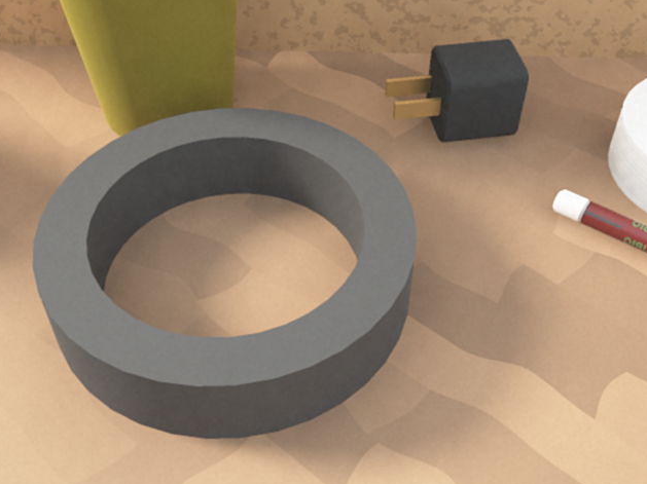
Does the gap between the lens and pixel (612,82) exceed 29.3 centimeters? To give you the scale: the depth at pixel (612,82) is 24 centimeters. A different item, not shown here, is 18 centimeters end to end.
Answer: no
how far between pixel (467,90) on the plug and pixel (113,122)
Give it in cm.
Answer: 9.1 centimeters
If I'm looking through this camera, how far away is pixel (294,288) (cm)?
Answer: 18.8 centimeters
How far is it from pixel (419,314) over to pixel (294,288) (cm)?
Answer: 2.8 centimeters
